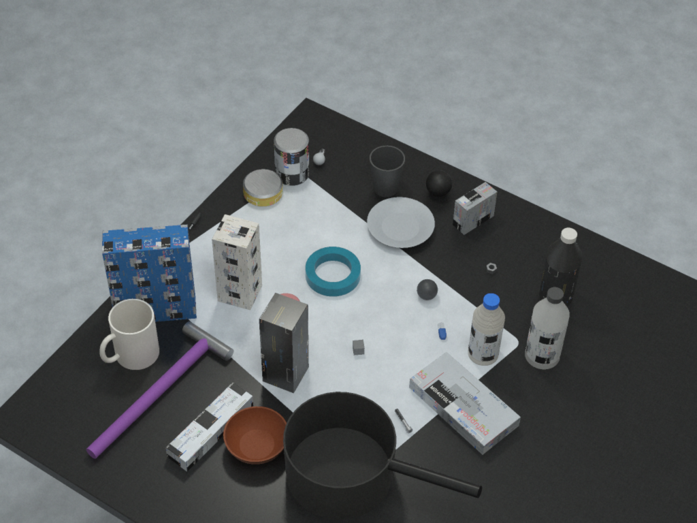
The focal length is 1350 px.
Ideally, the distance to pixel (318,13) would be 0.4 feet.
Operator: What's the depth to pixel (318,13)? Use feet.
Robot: The camera is 14.1 feet from pixel (318,13).
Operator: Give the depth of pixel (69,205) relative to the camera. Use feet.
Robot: Looks like 12.3 feet.
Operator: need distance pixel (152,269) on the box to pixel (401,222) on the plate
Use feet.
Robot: Just about 1.9 feet.
